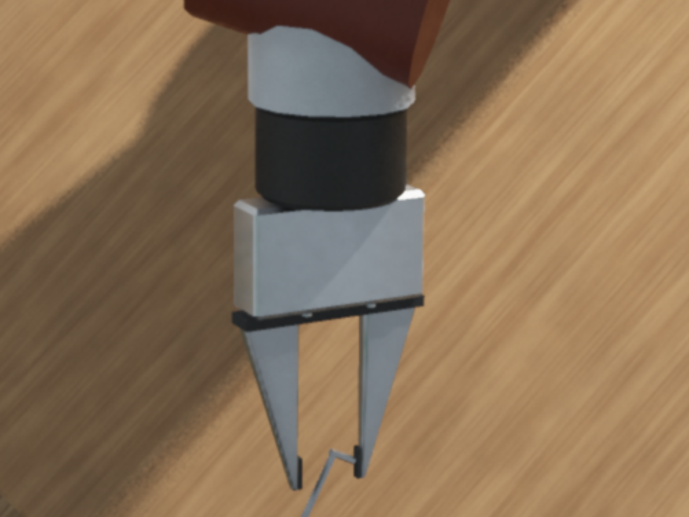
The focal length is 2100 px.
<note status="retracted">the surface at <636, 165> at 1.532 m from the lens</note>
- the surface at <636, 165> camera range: 1.317 m.
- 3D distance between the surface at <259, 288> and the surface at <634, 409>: 0.393 m.
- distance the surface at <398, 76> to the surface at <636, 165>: 0.417 m.
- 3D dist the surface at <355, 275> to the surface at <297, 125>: 0.084 m.
